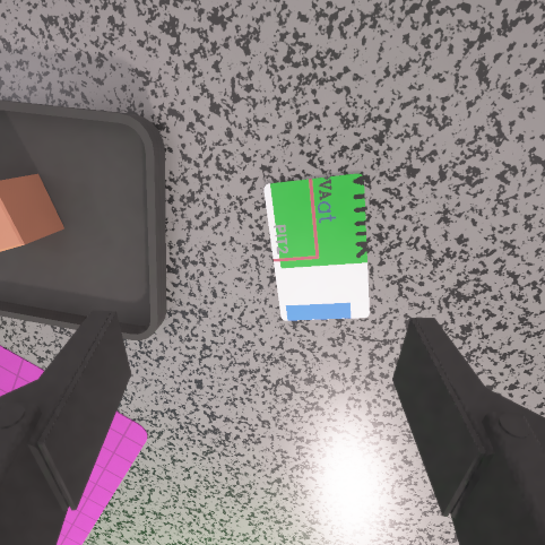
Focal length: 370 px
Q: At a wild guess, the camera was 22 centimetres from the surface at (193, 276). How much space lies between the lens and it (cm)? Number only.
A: 23.2
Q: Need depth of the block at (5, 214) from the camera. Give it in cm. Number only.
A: 19.1
